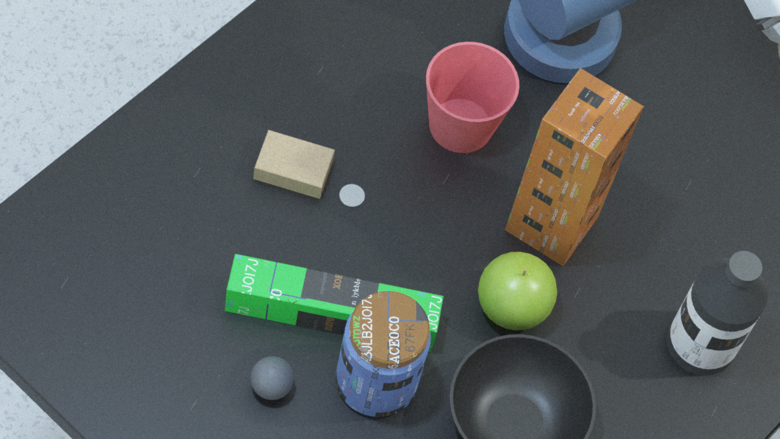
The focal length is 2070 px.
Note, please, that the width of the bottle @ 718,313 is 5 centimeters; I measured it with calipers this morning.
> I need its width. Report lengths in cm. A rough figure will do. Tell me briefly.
5 centimeters wide.
